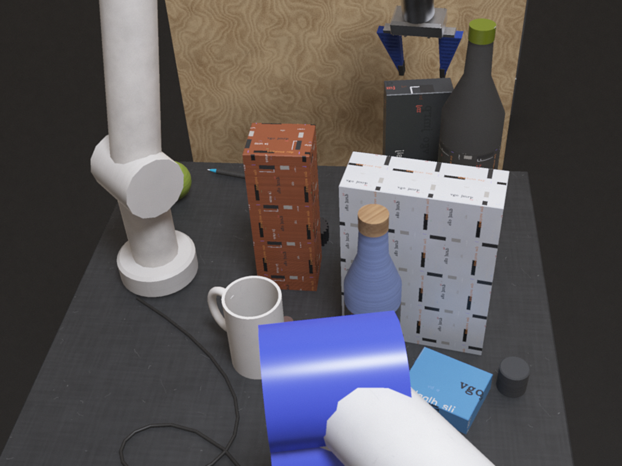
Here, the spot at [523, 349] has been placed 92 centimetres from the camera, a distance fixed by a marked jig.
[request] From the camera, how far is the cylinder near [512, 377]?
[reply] 84.9 centimetres
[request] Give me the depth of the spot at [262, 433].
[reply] 84.9 centimetres
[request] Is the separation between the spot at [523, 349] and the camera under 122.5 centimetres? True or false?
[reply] True
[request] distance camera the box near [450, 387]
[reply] 85.2 centimetres
